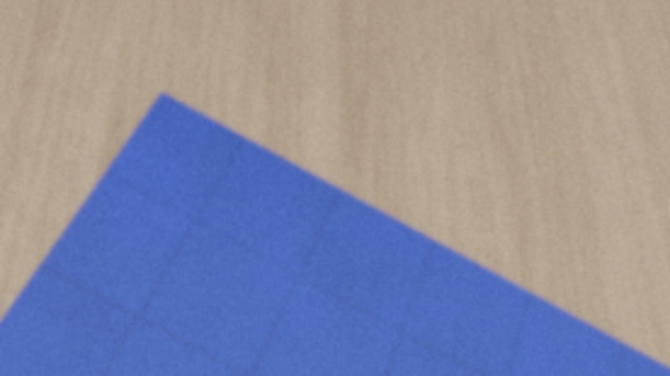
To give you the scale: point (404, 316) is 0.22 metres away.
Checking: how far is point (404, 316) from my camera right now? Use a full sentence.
The camera depth at point (404, 316) is 0.22 metres.
